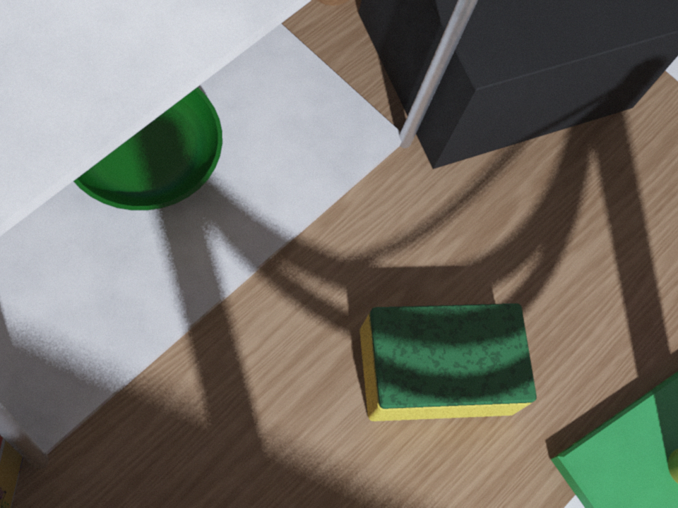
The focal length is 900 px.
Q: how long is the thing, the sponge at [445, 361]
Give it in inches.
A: 3.7 in
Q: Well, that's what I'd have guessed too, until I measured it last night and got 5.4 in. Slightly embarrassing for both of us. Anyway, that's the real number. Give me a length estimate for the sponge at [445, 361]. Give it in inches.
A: 5.4 in
